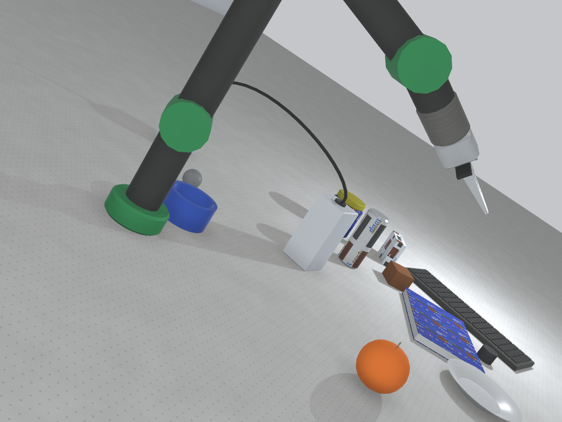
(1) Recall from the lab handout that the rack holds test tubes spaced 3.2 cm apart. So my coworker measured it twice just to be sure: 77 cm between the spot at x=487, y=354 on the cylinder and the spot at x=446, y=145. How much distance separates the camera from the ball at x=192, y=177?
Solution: 161.6 cm
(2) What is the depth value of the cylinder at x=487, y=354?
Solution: 173.7 cm
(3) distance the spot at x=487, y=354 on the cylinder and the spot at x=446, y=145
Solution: 77 cm
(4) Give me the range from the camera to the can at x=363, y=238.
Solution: 177.7 cm
